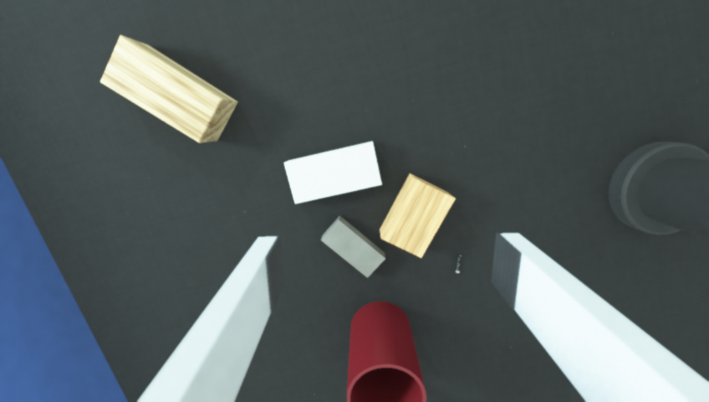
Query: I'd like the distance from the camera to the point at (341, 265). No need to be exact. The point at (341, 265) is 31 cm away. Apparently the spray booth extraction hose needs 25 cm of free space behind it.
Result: 31 cm
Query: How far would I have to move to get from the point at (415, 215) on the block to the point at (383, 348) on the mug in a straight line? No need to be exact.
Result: 10 cm
